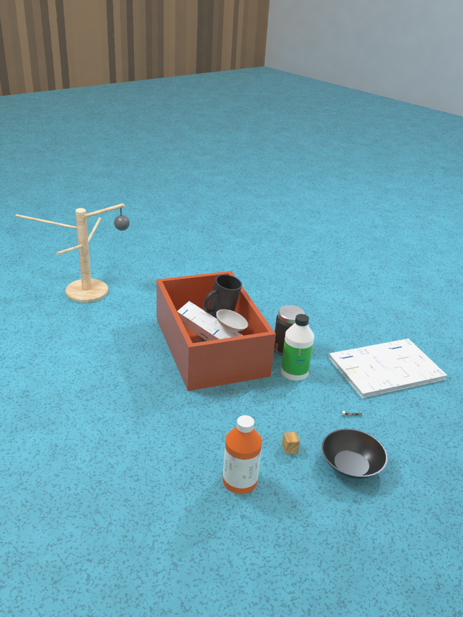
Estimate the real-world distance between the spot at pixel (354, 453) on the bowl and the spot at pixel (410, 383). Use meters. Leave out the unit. 0.28
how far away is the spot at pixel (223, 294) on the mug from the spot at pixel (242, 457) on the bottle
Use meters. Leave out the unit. 0.468
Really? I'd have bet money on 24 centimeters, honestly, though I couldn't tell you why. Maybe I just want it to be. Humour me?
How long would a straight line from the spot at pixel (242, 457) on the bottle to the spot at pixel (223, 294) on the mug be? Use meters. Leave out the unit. 0.468
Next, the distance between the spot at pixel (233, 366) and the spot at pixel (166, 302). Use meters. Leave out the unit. 0.233
